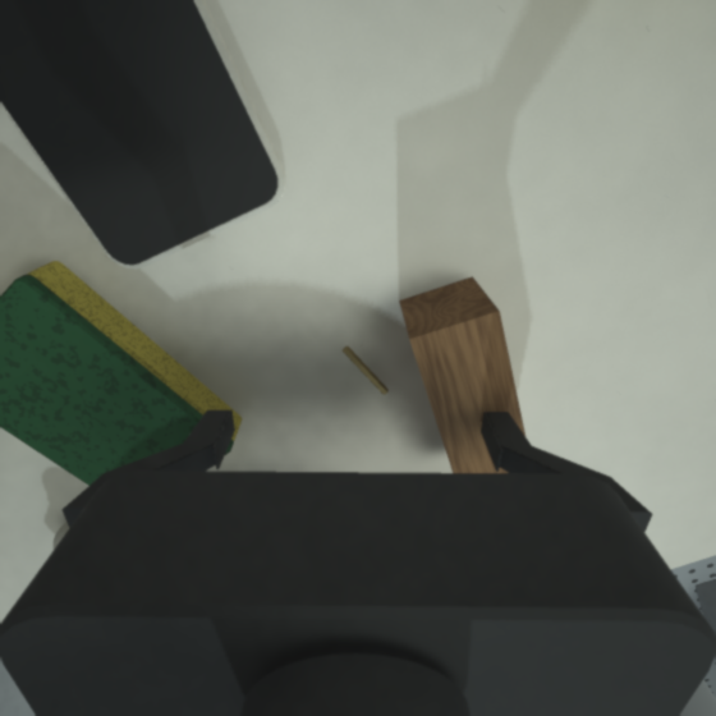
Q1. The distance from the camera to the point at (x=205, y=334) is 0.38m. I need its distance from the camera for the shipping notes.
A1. 0.38m.

